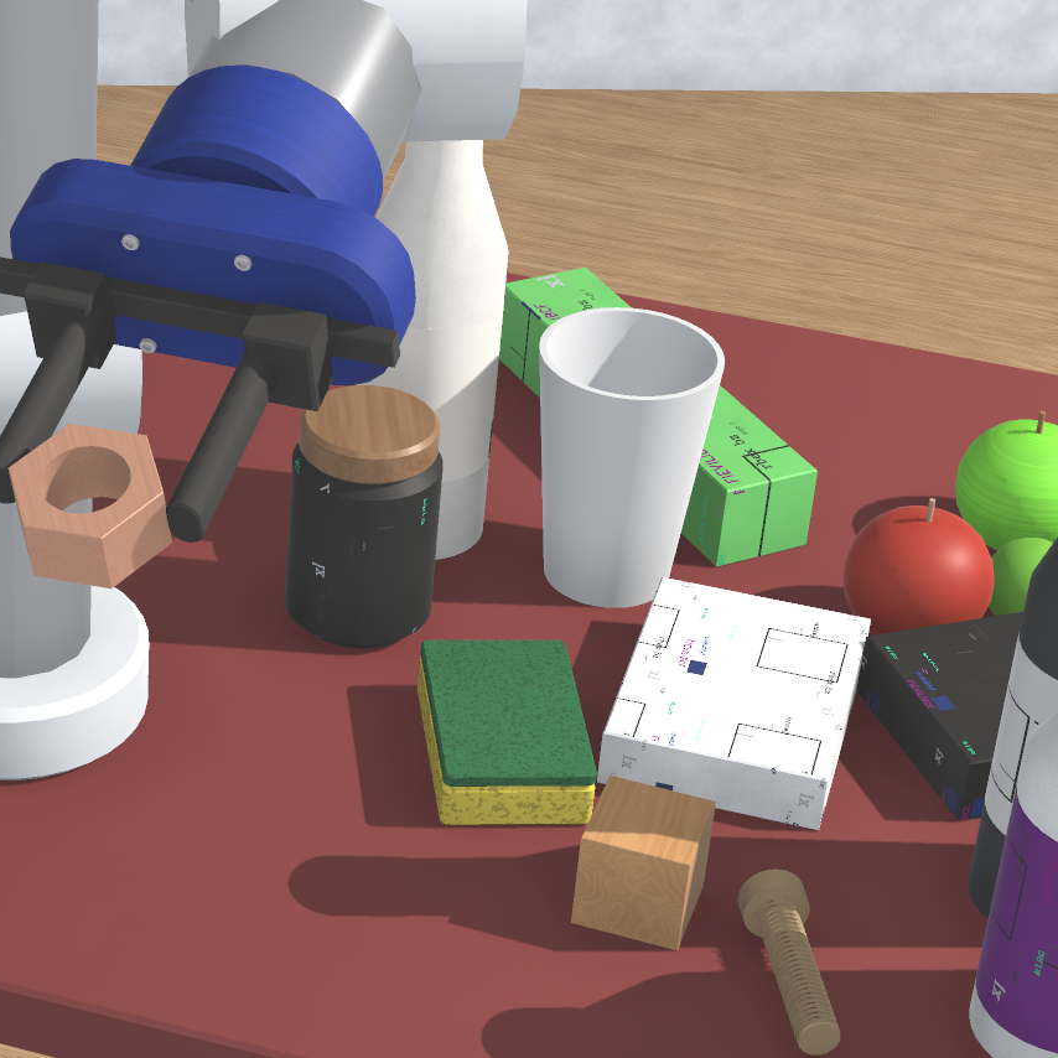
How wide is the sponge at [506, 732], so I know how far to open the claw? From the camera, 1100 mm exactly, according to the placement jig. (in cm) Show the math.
Depth ≈ 110.0 cm (your figure)
Edge pixels: (425, 734), (586, 730)
Size in pixels = √((586 - 425)² + (734 - 730)²) = 161 px
Focal length ≈ 3190 px
Real size = depth × size in pixels / focal length = 110.0 × 161 / 3190 = 5.6 cm
